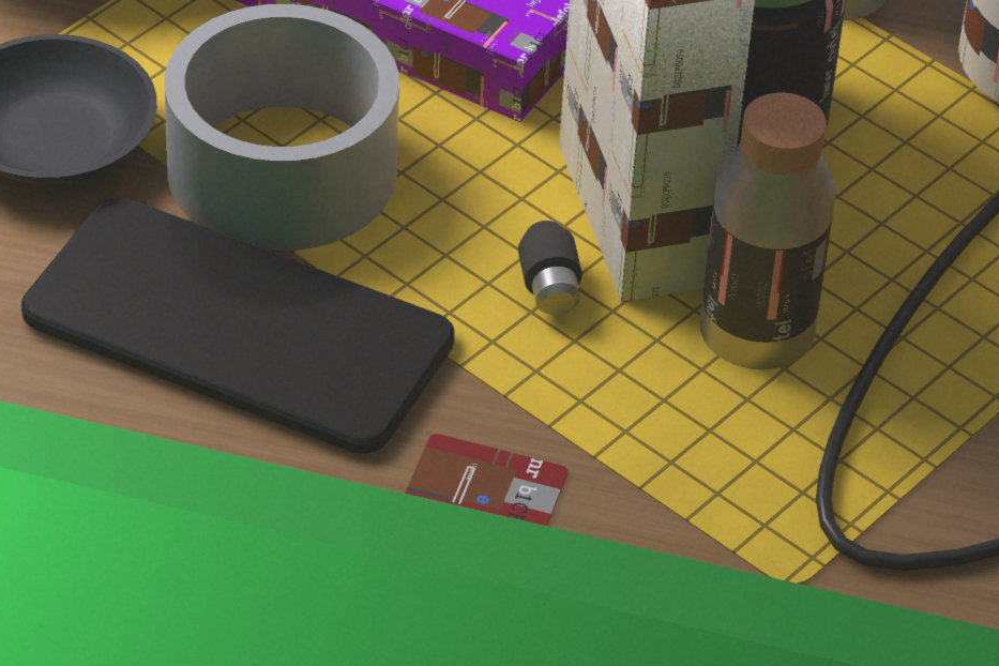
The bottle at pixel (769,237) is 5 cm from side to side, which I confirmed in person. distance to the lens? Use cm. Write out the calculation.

True size ≈ 5.0 cm (as stated)
Endpoints: (711, 223), (829, 239)
Apparent size = √((829 − 711)² + (239 − 223)²) = 119 px
Focal length ≈ 3610 px
Distance from the camera = focal length × true size / apparent size = 3610 × 5.0 / 119 = 151.7 cm
